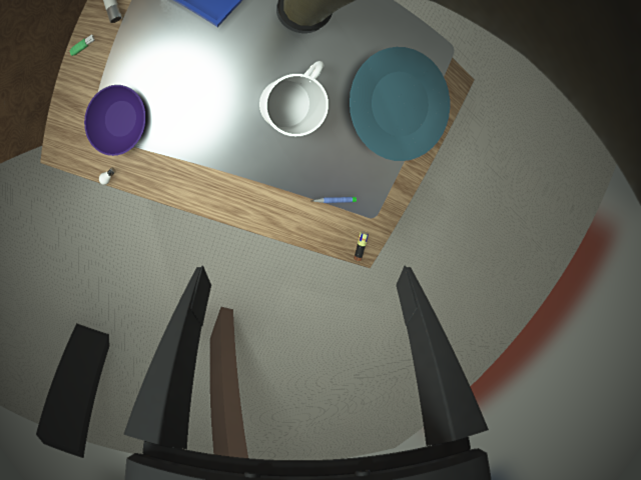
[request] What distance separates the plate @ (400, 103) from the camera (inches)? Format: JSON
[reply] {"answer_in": 18.3}
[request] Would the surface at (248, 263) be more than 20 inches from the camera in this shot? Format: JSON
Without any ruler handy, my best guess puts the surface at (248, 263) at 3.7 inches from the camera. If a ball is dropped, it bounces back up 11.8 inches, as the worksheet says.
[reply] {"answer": true}
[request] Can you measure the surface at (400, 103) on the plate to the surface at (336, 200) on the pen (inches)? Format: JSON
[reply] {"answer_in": 8.9}
